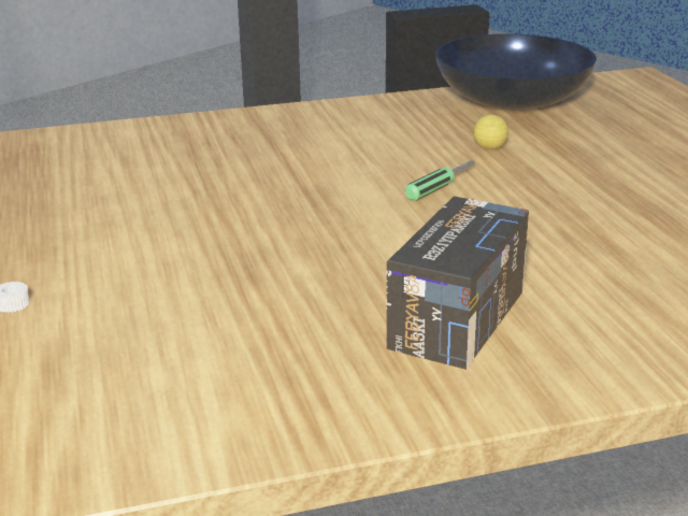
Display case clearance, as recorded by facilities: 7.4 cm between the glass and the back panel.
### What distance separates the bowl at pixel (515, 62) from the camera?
134 cm.

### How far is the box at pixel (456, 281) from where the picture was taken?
71.3 cm.

